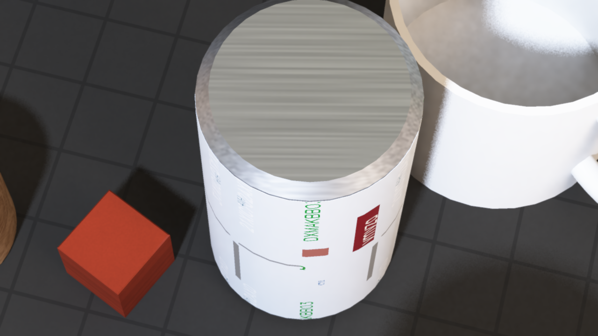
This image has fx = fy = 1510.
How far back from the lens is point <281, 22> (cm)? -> 43.8
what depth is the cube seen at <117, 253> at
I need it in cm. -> 51
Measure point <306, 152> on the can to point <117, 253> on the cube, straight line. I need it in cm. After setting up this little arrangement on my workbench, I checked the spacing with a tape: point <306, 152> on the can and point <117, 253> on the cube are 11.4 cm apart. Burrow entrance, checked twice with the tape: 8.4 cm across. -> 11.4
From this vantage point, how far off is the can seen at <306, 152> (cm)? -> 42.4
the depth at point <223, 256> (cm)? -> 51
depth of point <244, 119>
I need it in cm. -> 42.8
